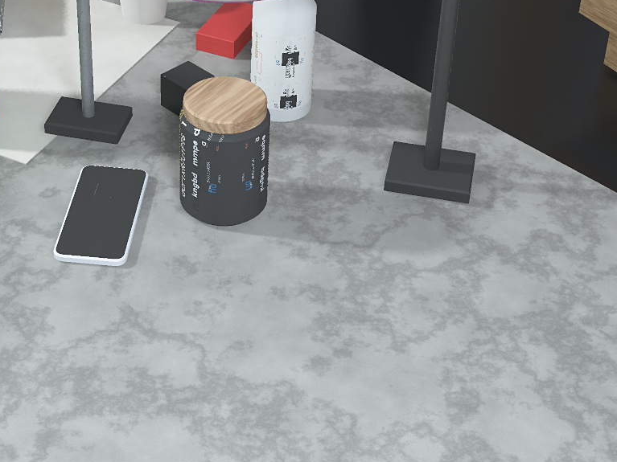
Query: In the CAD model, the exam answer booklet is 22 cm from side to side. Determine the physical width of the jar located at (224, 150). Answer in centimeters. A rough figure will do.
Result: 8
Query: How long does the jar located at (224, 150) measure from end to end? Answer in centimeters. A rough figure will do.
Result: 14
